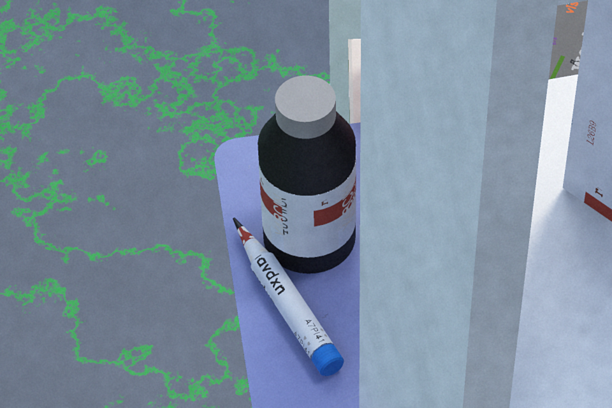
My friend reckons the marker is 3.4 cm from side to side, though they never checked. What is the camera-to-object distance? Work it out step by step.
Actual size: about 1.4 cm
Edges: (273, 302), (295, 288)
Size in pixels = sqrt((295 - 273)^2 + (302 - 288)^2) = 26 px
Focal length: about 1990 px
Distance = focal length * actual size / size in pixels = 1990 * 1.4 / 26 = 107.2 cm
